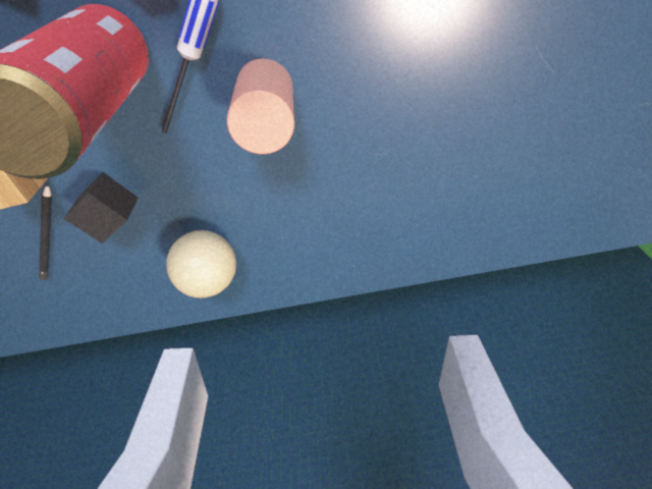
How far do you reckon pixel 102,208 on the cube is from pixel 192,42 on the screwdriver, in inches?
6 in
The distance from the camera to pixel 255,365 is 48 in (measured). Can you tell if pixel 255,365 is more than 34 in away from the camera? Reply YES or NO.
YES
